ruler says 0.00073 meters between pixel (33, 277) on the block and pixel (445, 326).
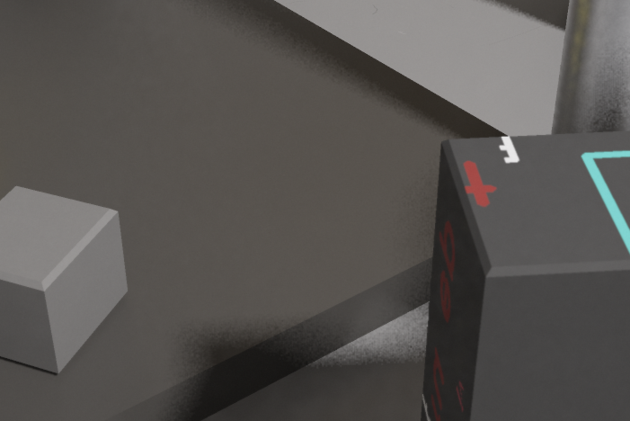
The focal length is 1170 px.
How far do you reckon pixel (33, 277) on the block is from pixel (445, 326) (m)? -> That 0.00073 meters doesn't fit this picture. I'd estimate 0.081 meters.
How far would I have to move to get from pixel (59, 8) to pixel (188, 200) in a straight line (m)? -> 0.109 meters
